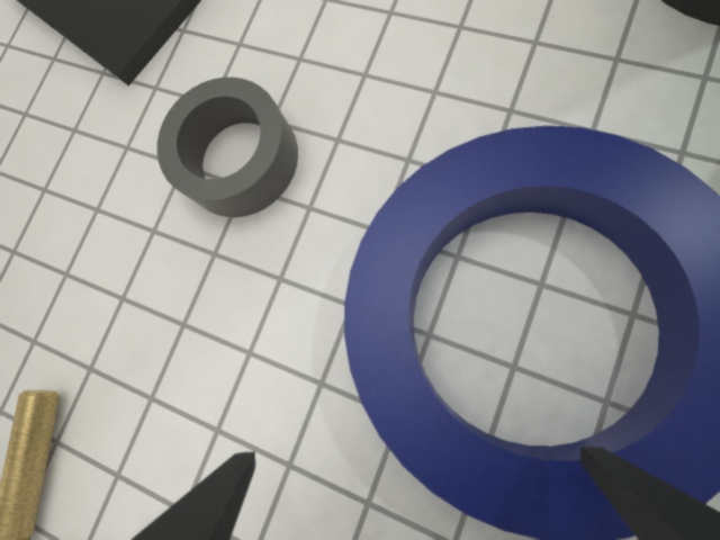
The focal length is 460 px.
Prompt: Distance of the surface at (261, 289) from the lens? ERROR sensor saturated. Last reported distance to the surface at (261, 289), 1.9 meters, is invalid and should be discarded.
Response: ~0.17 meters.

